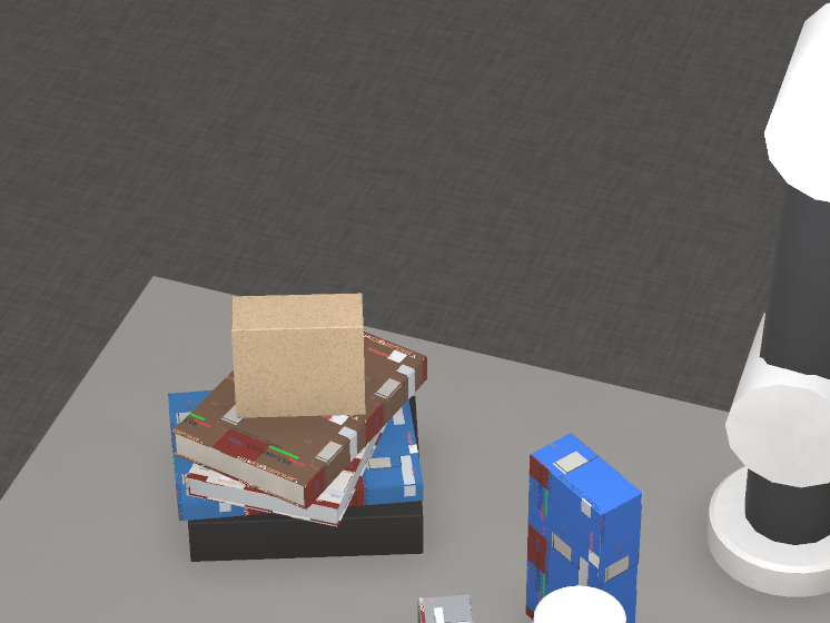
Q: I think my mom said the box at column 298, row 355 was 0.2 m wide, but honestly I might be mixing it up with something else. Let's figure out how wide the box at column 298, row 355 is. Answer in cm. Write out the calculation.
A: Depth ≈ 250.3 cm
Edges: (233, 357), (363, 354)
Apparent size = √((363 − 233)² + (357 − 354)²) = 130 px
Focal length ≈ 3180 px
True size = depth × apparent size / focal length = 250.3 × 130 / 3180 = 10.2 cm
